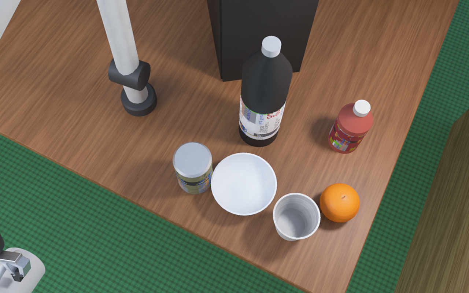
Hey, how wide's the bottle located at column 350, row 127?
~7 cm
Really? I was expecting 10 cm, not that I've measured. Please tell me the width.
~7 cm
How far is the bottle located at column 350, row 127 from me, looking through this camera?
~87 cm
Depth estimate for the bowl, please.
~94 cm
